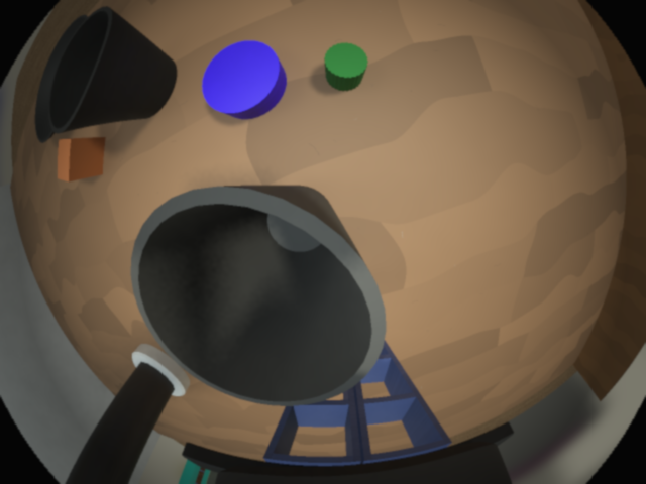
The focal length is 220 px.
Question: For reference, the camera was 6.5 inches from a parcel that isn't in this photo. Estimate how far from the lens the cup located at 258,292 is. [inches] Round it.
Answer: 4

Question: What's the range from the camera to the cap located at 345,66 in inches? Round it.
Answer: 3

